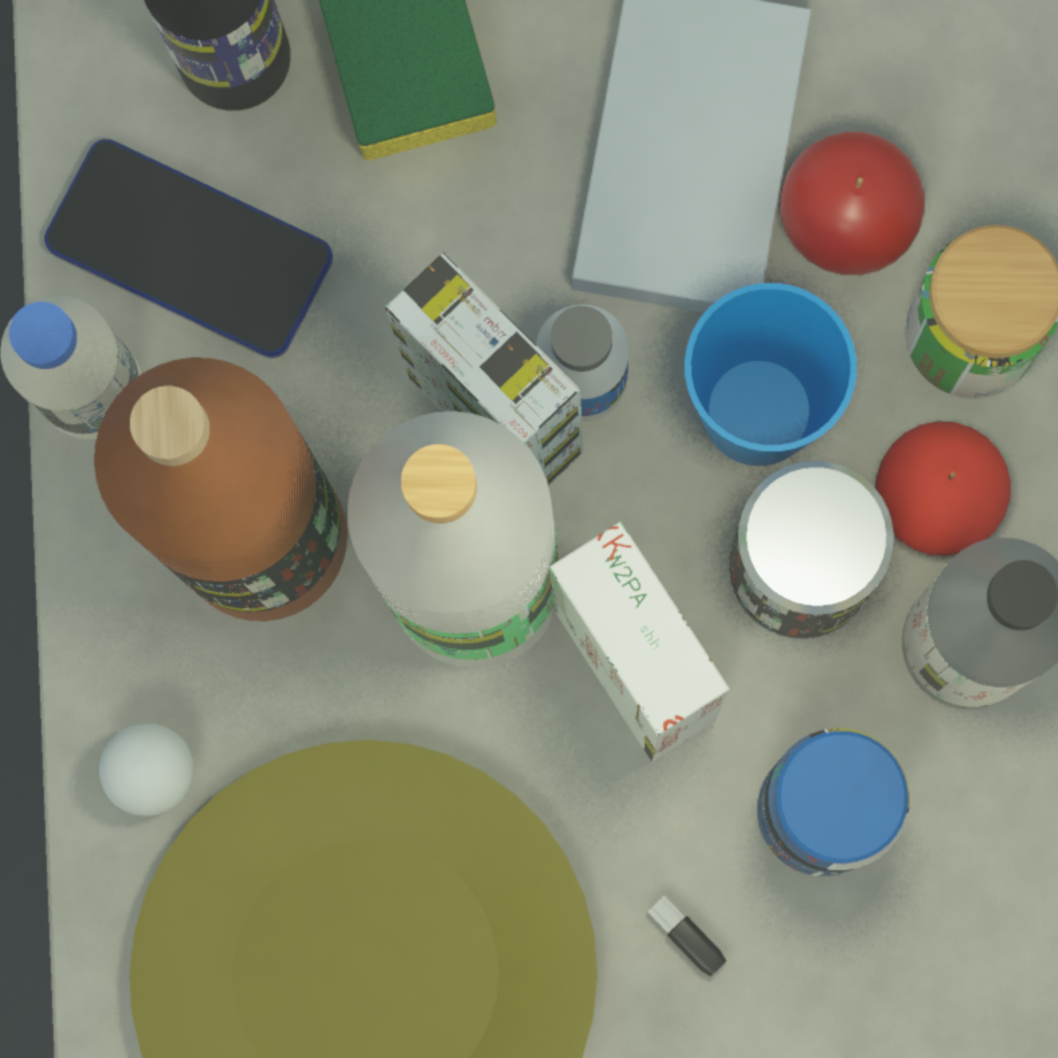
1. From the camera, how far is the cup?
1.45 m.
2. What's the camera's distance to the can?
1.32 m.
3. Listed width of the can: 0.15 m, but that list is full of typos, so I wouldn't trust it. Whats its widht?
0.07 m.
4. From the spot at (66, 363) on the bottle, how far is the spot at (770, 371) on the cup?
0.36 m.
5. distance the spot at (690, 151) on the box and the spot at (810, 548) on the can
0.24 m.
